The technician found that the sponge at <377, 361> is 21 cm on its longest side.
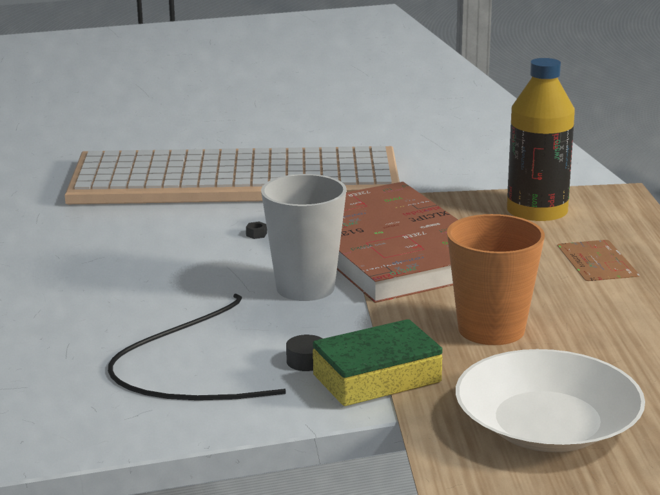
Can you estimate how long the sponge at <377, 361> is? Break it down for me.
Real span = 21.0 cm (given)
Answer: 21.0 cm
